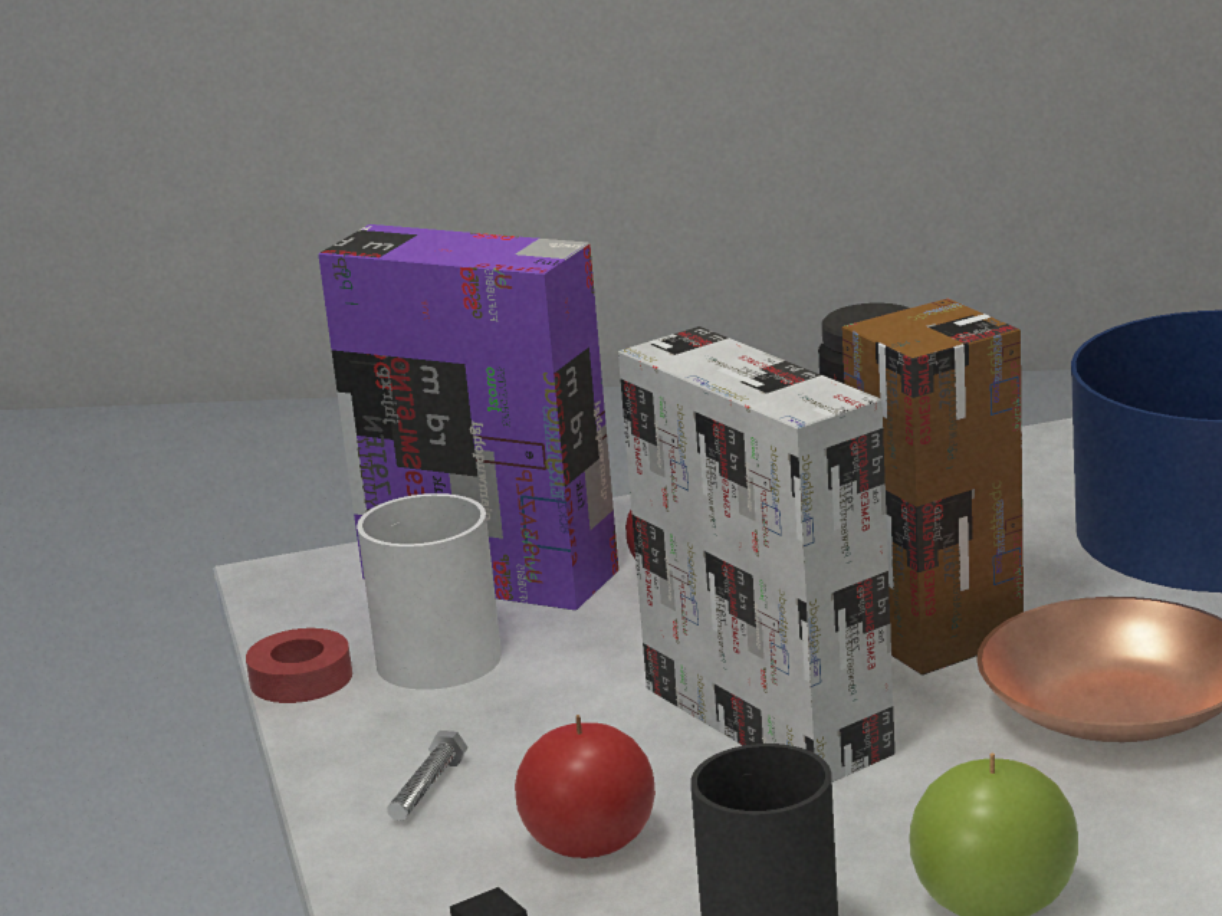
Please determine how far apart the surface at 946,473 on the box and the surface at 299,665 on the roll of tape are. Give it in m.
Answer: 0.4 m
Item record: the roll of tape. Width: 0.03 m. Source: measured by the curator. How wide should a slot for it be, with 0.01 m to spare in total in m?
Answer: 0.04 m
